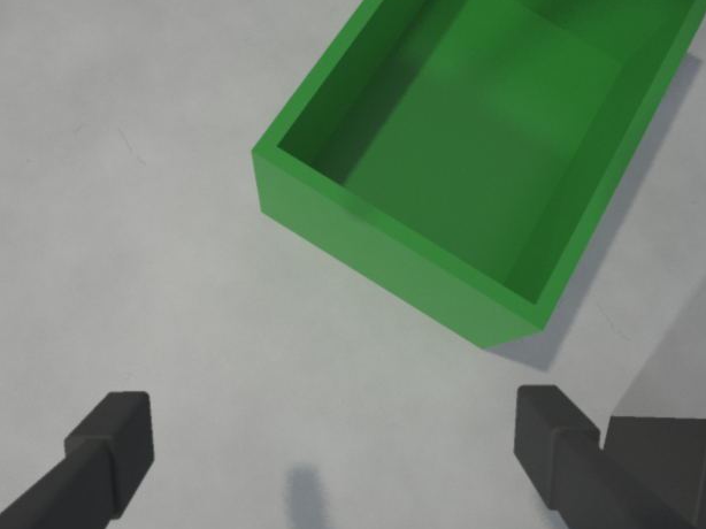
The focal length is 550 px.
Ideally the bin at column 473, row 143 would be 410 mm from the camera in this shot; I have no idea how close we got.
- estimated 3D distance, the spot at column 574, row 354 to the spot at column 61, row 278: 260 mm
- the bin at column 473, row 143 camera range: 308 mm
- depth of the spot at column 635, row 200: 313 mm
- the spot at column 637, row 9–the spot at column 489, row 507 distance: 268 mm
